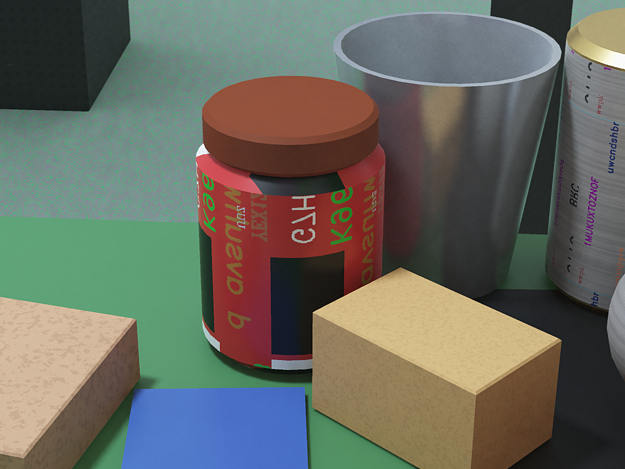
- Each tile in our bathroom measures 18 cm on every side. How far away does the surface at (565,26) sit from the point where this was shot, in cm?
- about 186.2 cm
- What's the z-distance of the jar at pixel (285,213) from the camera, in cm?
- about 46 cm
